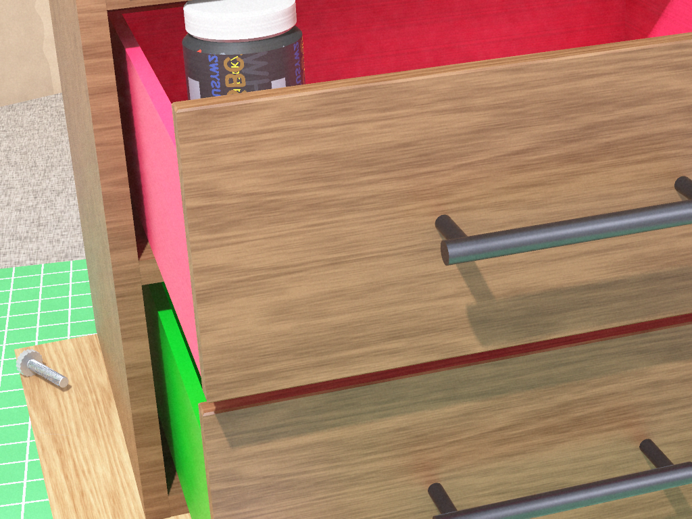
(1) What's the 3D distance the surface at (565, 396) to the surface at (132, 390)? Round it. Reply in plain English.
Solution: My estimate is 25 cm.
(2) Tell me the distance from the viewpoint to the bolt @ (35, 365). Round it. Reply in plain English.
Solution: Around 98 cm.
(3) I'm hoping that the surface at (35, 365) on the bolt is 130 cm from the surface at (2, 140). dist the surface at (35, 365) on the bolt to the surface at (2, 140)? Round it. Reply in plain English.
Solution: Around 262 cm, point to point.
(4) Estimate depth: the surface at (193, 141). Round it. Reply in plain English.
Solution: The depth is 56 cm.
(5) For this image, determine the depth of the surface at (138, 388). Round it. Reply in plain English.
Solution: About 79 cm.
